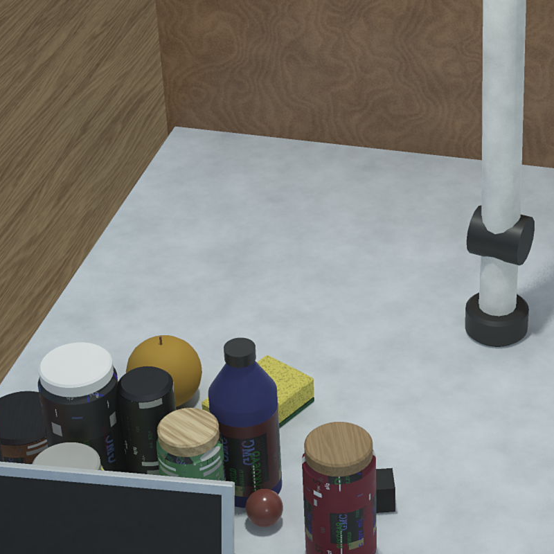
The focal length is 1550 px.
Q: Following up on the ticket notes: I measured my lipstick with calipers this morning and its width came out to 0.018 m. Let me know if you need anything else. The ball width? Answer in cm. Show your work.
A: Depth ≈ 148.3 cm
Edges: (246, 507), (282, 507)
Apparent size = 282 - 246 = 36 px
Real size = depth × apparent size / focal length = 148.3 × 36 / 1550 = 3.4 cm
